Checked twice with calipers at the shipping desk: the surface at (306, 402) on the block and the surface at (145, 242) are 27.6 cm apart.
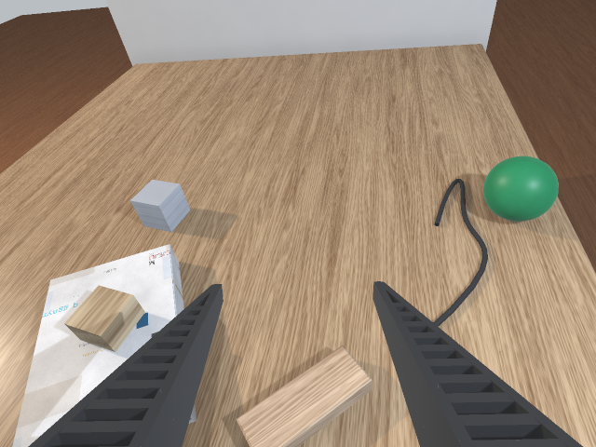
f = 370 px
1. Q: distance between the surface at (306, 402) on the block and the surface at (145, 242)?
27.6 cm
